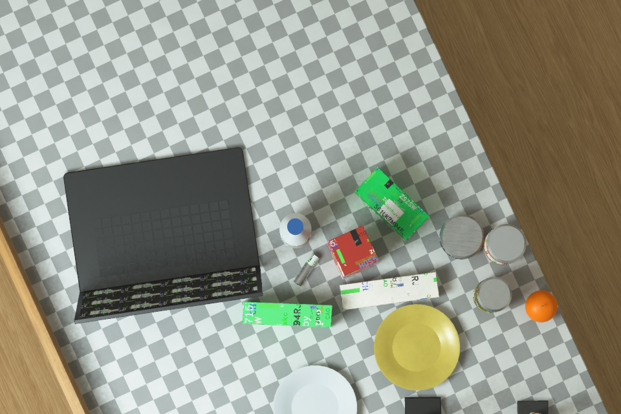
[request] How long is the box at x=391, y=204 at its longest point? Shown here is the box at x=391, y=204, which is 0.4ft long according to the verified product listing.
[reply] It's 0.4ft.
